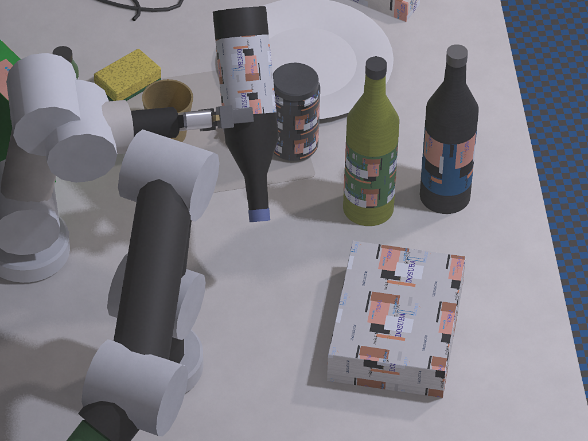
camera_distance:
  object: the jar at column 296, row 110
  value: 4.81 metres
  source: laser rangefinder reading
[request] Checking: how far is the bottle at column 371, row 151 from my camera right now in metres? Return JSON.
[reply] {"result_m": 4.67}
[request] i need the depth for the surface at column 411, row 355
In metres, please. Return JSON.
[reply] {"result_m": 4.53}
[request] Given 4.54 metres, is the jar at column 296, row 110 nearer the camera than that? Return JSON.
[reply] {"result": false}
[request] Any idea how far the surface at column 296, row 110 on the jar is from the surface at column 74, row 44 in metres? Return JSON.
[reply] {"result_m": 0.52}
